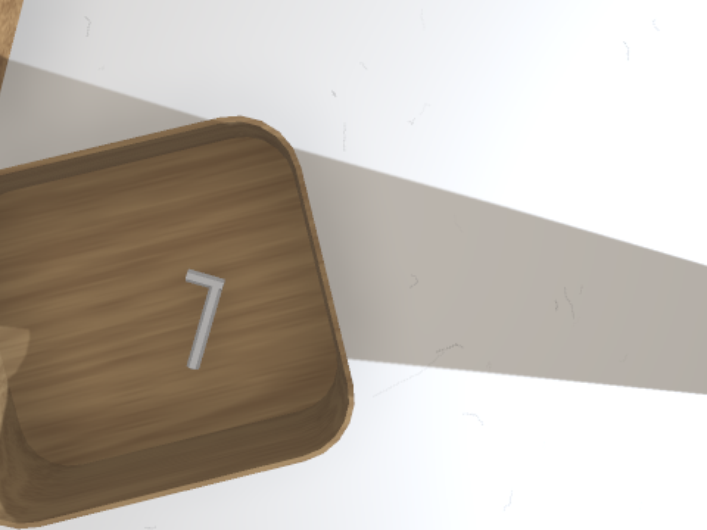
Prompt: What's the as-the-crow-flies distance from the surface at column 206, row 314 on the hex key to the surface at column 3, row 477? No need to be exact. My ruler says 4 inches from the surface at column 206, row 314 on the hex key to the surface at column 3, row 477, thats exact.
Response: 4 inches.

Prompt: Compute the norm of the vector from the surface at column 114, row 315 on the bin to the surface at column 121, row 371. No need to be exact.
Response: 1 inch.

